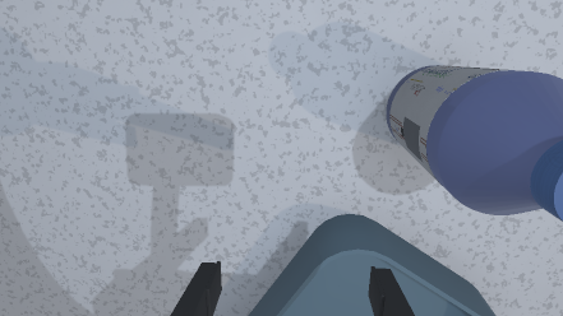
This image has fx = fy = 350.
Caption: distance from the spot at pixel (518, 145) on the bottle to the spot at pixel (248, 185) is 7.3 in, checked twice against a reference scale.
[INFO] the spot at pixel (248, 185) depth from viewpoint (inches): 10.5
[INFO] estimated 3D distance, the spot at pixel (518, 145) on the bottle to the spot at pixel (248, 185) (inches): 7.3
